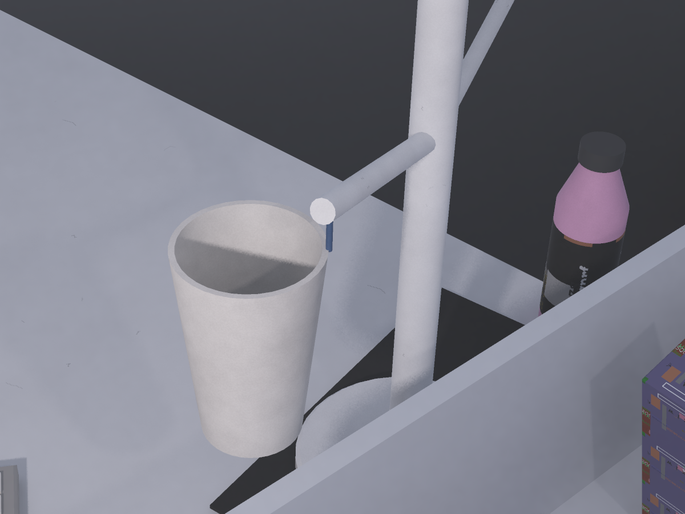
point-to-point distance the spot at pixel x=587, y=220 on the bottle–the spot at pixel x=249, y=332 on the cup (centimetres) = 36.9
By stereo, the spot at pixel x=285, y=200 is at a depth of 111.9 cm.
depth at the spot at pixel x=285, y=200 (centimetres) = 111.9
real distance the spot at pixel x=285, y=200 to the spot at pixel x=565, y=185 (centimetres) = 27.6
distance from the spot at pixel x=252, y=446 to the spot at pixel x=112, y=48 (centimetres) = 213.4
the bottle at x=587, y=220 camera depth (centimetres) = 91.4
